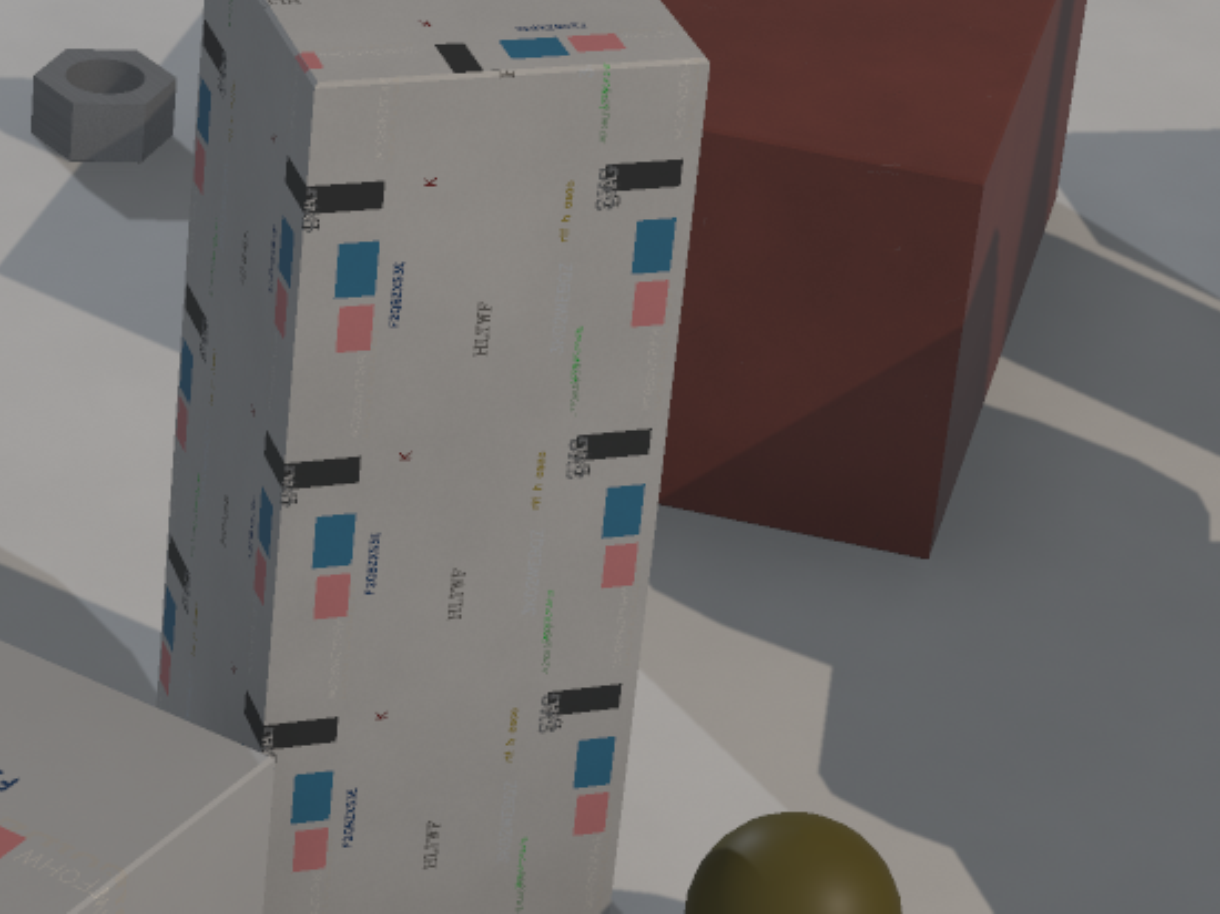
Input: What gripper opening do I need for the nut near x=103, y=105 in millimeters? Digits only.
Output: 37
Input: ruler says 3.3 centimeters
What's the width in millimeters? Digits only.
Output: 33
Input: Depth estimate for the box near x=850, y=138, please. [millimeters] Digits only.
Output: 958
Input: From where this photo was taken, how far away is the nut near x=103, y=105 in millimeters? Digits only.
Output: 1098
